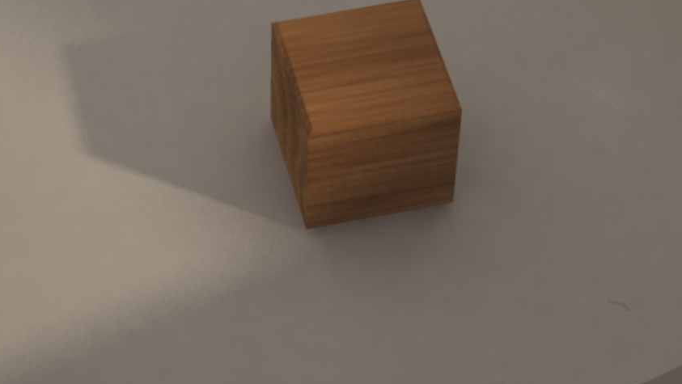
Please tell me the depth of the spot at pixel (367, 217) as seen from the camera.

about 46.8 centimetres

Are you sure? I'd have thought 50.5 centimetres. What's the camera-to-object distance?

about 46.8 centimetres

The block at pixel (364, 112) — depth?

about 44.9 centimetres

